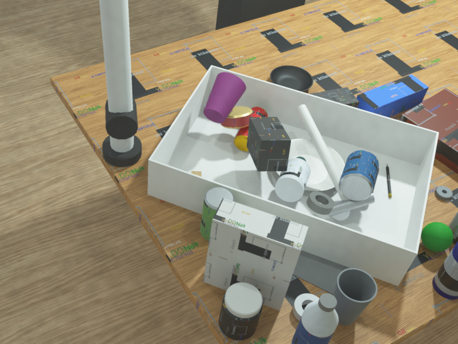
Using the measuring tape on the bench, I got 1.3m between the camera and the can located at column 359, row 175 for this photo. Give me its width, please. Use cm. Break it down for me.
Distance ~ 130.0 cm (as stated)
Opposite edges: (343, 170), (374, 180)
Size in pixels = sqrt((374 - 343)**2 + (180 - 170)**2) = 33 px
Focal length ~ 580 px
Real size = distance * size in pixels / focal length = 130.0 * 33 / 580 = 7.4 cm
